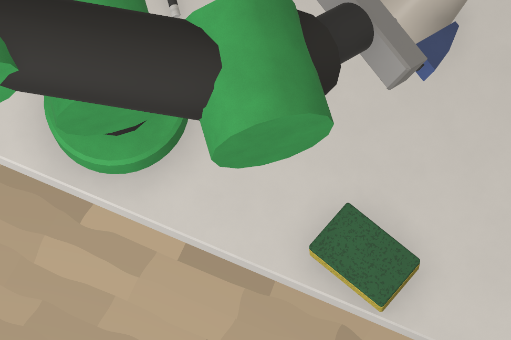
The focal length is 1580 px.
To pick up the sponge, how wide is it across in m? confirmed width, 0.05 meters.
0.05
